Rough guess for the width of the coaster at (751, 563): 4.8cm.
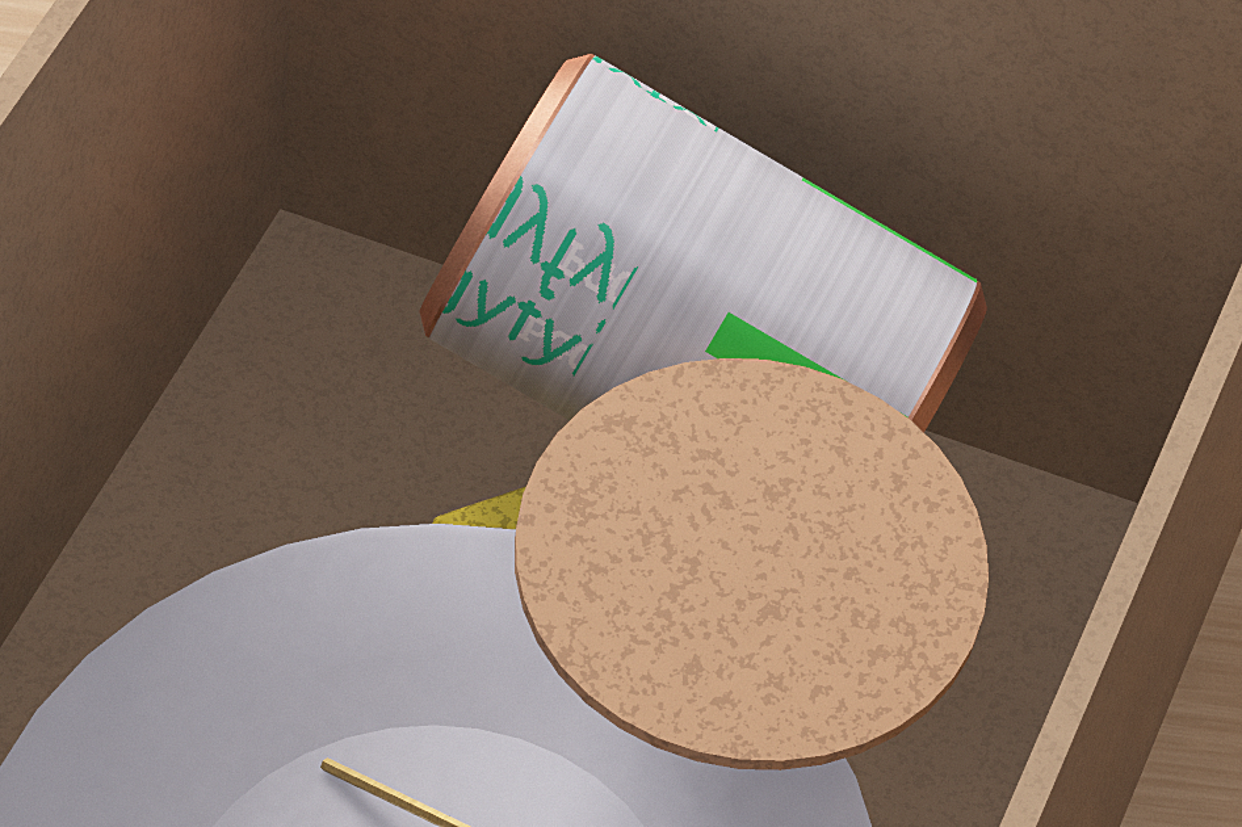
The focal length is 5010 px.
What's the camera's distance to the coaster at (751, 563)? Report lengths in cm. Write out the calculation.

Physical size ≈ 10.1 cm
Edges: (517, 522), (984, 605)
Size in the image = √((984 - 517)² + (605 - 522)²) = 474 px
Depth = focal length × physical size / size in the image = 5010 × 10.1 / 474 = 106.8 cm
